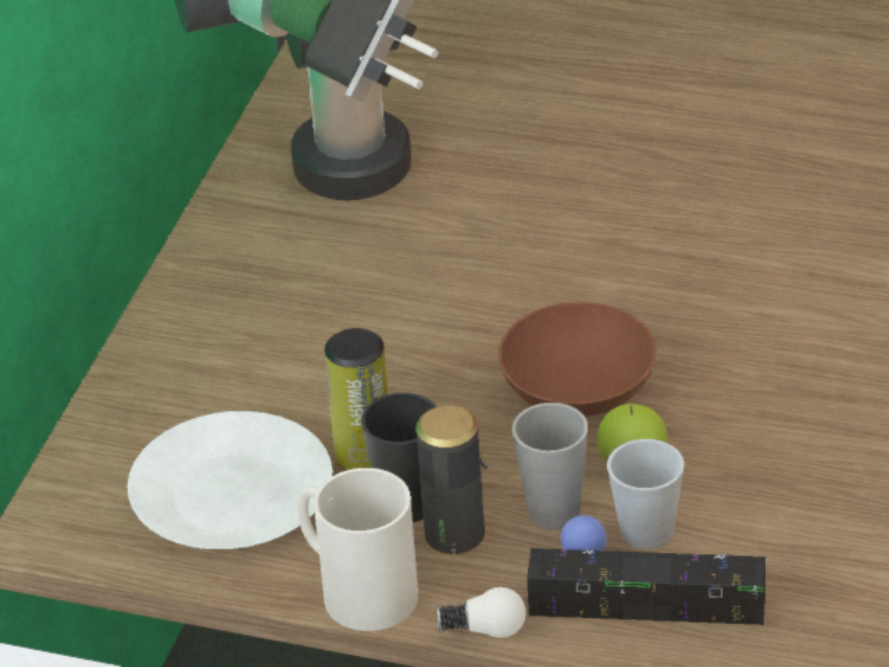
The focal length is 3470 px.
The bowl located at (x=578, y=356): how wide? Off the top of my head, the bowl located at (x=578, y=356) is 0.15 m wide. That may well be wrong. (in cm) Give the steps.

Distance ≈ 319.4 cm
Opposite edges: (502, 340), (650, 371)
Span in the image = sqrt((650 - 502)^2 + (371 - 340)^2) = 151 px
Real span = distance * span in the image / focal length = 319.4 * 151 / 3470 = 13.9 cm
